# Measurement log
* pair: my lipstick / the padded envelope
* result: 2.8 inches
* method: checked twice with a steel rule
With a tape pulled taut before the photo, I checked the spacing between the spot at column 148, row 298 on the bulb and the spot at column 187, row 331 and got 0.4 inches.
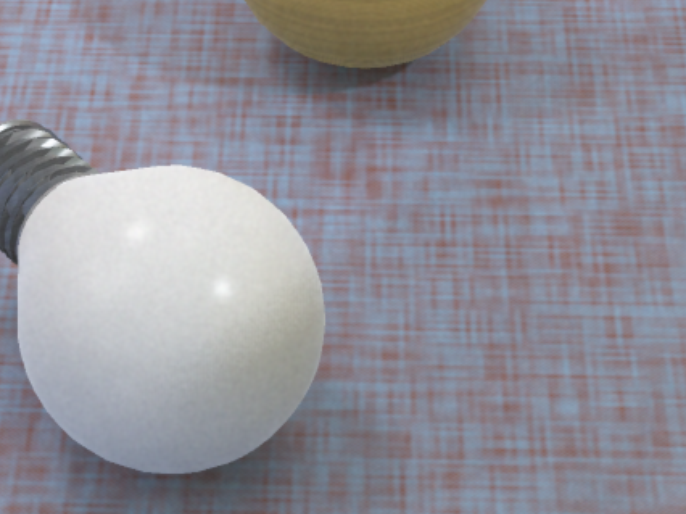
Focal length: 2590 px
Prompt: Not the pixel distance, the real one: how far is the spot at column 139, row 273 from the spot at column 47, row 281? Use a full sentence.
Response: A string stretched from the spot at column 139, row 273 to the spot at column 47, row 281 would measure 0.9 inches.

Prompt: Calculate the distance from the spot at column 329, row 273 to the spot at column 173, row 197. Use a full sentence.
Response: Taking depth into account, the spot at column 329, row 273 and the spot at column 173, row 197 are 3.6 inches apart.

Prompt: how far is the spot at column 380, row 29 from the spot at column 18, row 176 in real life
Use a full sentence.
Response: The straight-line distance between the spot at column 18, row 176 and the spot at column 380, row 29 is 4.5 inches.

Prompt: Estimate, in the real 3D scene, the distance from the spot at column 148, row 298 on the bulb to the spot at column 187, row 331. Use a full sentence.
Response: From the spot at column 148, row 298 on the bulb to the spot at column 187, row 331 it is 0.4 inches.

